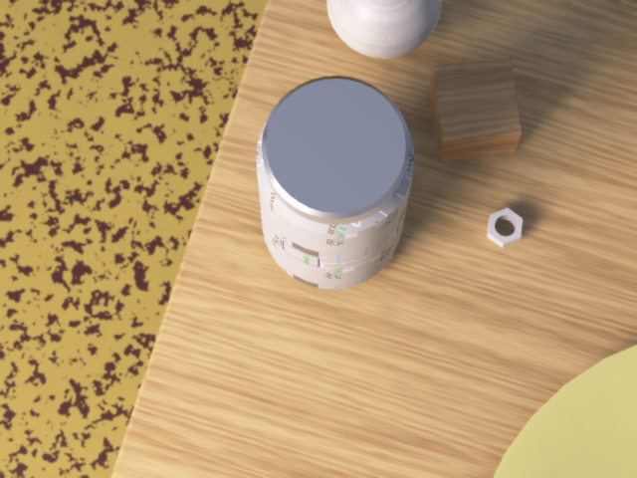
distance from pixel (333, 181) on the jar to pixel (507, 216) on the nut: 16.1 centimetres
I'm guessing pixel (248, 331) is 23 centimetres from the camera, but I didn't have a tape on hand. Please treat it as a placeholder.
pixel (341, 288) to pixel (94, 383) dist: 95.1 centimetres
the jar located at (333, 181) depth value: 85.9 centimetres
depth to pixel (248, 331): 98.7 centimetres
